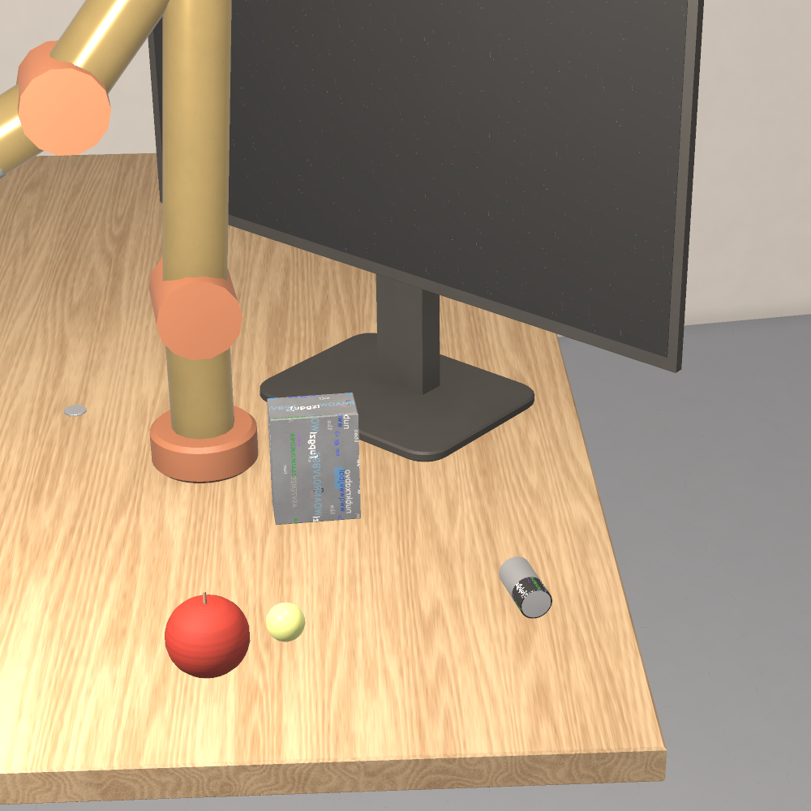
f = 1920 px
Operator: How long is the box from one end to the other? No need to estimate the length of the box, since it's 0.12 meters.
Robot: You said it's 0.12 meters.
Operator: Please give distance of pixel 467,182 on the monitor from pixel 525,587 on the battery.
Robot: I get 0.43 meters.
